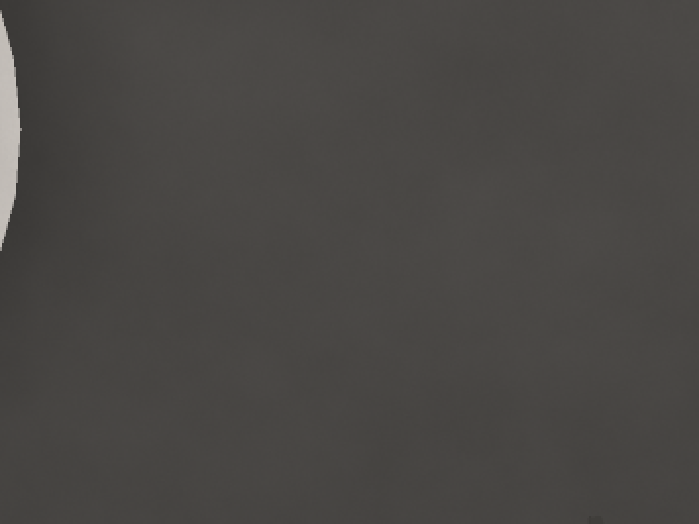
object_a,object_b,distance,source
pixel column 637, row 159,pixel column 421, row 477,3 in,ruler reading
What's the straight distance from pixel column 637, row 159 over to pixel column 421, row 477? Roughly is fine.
3 in

